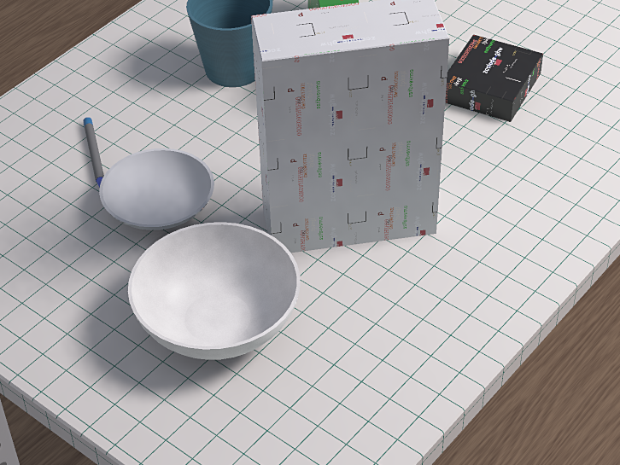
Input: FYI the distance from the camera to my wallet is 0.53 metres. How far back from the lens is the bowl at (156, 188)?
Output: 1.28 metres
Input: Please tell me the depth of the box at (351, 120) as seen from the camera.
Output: 1.122 metres
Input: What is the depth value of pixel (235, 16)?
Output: 1.408 metres
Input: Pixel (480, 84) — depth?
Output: 1.344 metres
